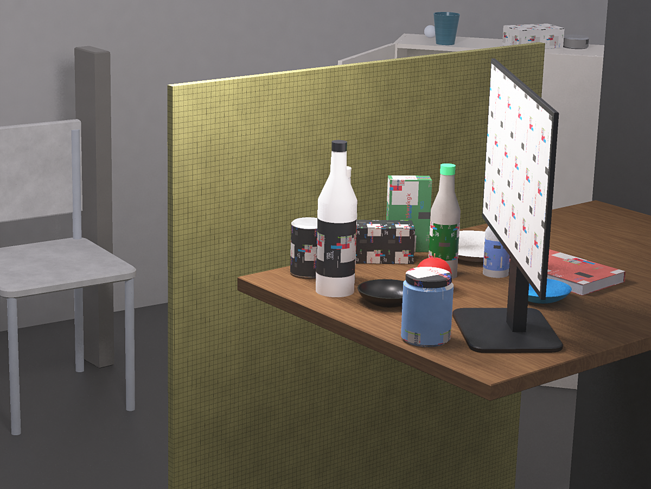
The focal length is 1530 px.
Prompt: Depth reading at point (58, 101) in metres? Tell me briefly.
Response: Estimated at 5.33 m.

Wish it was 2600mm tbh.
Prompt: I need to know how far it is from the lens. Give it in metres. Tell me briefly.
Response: Around 5.33 m.

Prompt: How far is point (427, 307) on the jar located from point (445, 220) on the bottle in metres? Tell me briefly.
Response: About 0.41 m.

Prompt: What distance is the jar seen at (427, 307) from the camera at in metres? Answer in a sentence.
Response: That's 2.69 m.

